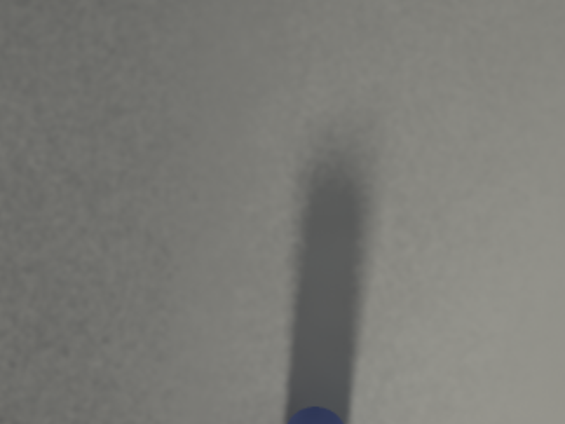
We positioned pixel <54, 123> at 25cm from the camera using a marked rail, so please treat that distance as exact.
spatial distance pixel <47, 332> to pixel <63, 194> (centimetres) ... 4.8
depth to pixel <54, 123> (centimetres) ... 25
